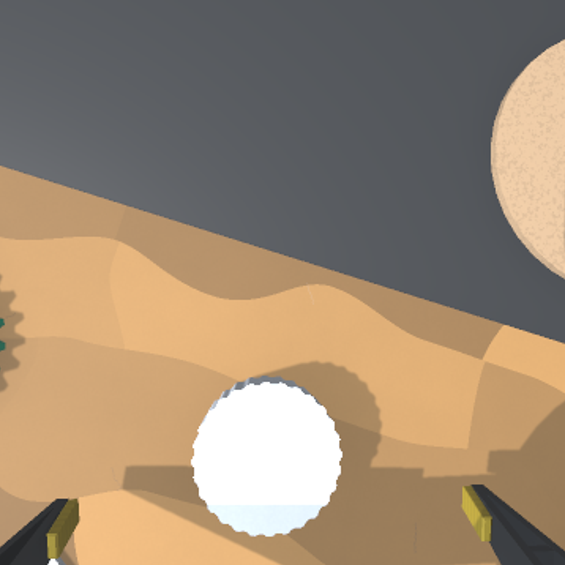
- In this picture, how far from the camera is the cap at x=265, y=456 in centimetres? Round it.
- about 15 cm
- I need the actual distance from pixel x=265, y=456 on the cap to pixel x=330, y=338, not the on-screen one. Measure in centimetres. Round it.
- about 4 cm
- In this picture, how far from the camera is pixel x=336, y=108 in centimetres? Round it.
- about 18 cm
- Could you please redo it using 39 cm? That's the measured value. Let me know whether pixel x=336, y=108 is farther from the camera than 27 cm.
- yes
